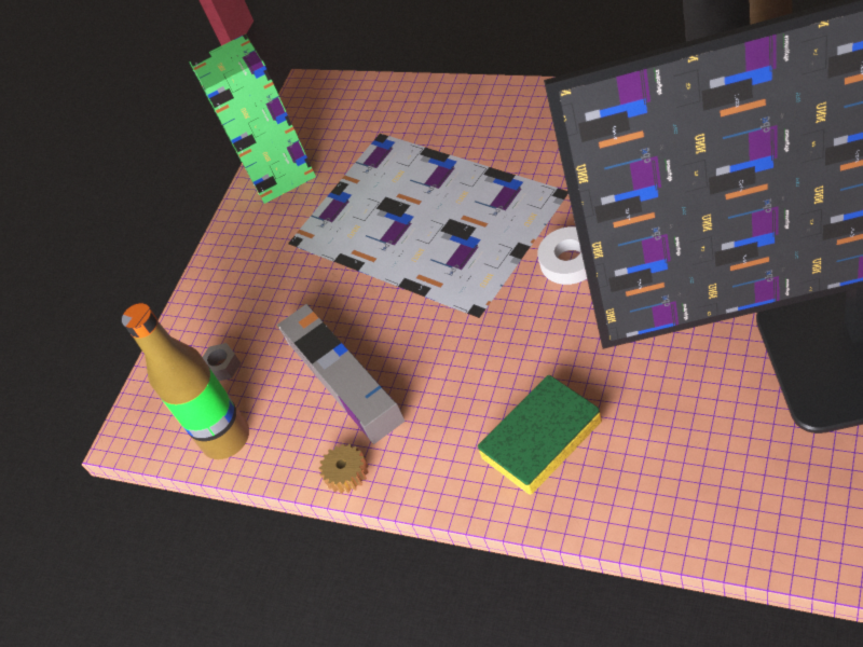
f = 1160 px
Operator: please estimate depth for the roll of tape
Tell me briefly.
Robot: 132.4 cm or so.
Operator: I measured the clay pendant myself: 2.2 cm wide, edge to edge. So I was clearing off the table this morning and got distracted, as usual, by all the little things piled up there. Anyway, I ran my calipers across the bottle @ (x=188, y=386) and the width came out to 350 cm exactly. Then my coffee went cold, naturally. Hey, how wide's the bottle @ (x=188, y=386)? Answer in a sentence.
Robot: I think there's been a mix-up: it looks like 5.9 cm, not 350 cm.
